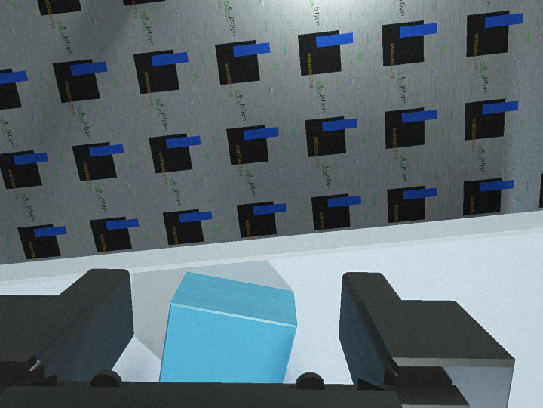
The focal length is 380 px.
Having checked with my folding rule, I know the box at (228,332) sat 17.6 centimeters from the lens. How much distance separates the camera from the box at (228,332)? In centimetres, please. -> 17.6
